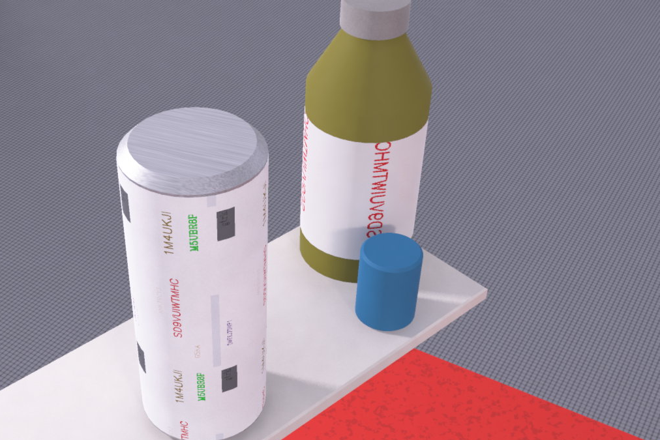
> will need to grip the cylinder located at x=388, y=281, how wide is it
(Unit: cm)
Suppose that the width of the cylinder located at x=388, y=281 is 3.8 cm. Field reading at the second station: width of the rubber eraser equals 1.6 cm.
No need to estimate: it's 3.8 cm.
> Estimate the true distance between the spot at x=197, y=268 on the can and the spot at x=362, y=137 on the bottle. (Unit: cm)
Straight line: 17.3 cm.
